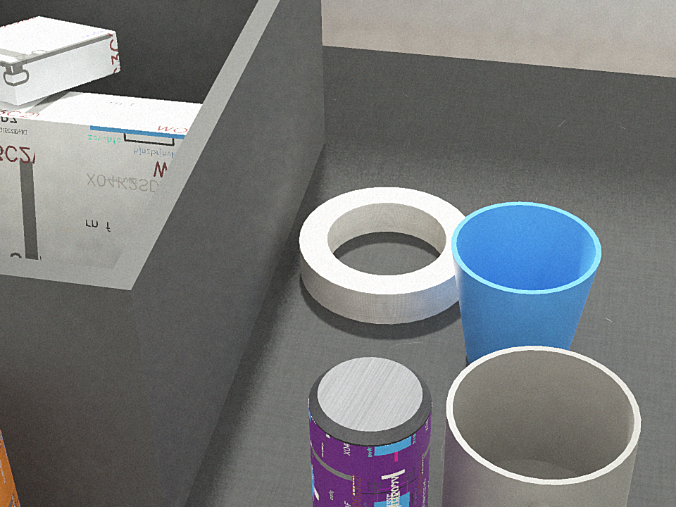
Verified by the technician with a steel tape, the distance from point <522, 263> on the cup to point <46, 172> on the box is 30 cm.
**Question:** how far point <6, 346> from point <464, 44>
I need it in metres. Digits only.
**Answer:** 0.636

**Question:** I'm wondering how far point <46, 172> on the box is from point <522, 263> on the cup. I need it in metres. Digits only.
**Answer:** 0.3

